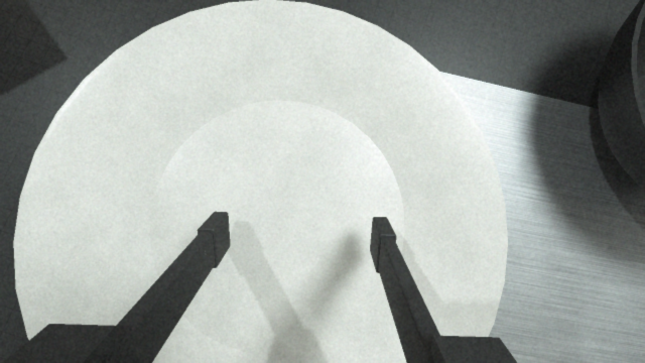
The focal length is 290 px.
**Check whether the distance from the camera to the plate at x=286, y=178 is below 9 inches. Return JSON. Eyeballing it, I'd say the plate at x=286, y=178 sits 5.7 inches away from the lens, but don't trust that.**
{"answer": true}

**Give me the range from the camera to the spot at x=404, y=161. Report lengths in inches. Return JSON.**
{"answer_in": 6.8}

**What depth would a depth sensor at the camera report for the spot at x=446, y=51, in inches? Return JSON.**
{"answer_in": 7.6}

